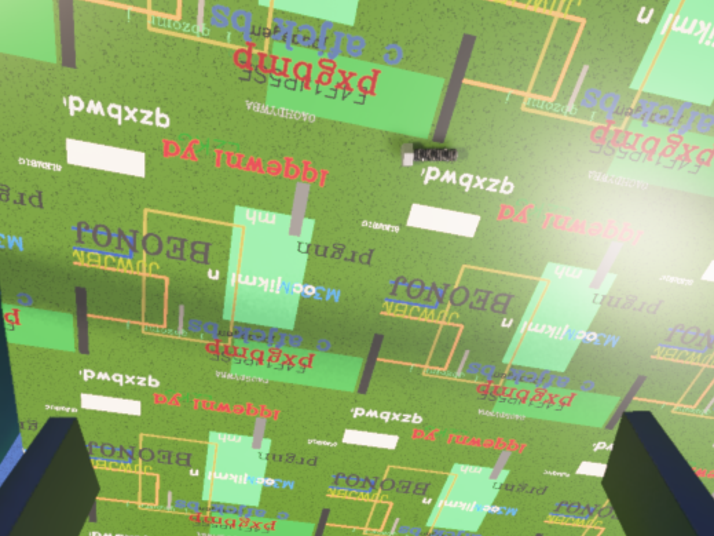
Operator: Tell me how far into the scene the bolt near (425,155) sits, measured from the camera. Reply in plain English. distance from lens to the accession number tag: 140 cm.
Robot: I'd say 31.9 cm.
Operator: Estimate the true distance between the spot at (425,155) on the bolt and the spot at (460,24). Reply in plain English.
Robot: It comes to 7.1 cm.
